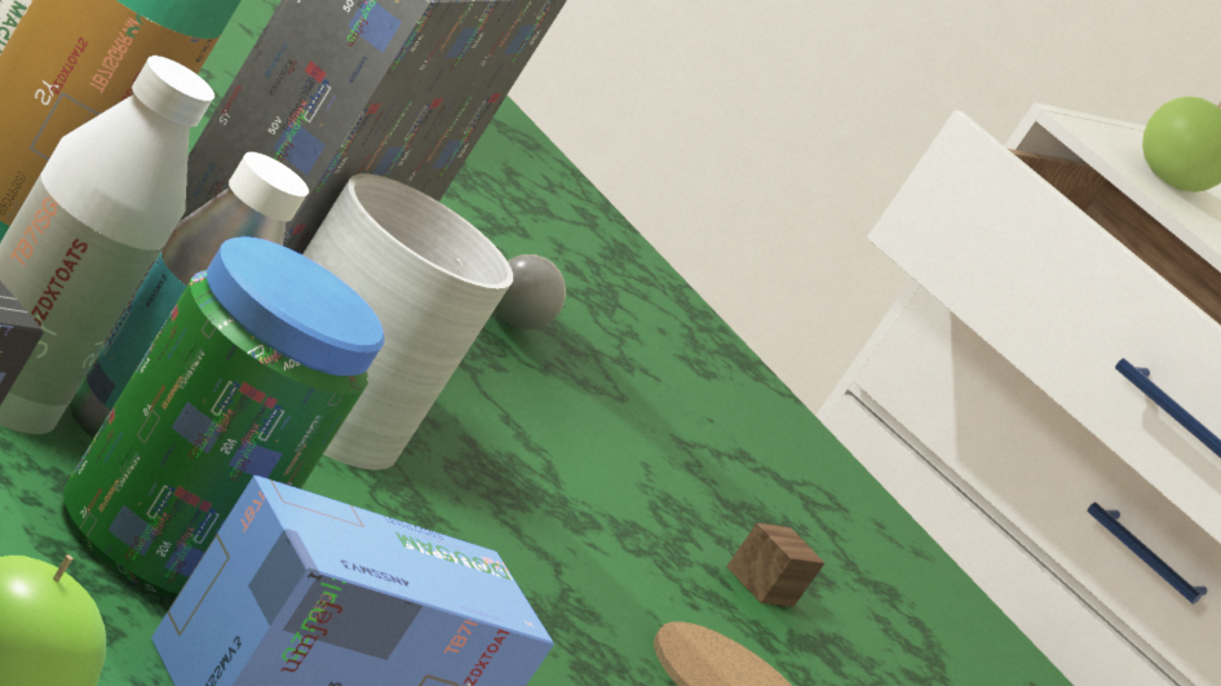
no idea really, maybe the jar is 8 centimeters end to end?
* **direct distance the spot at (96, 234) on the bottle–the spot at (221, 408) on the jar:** 10 centimeters.
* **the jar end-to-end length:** 14 centimeters.
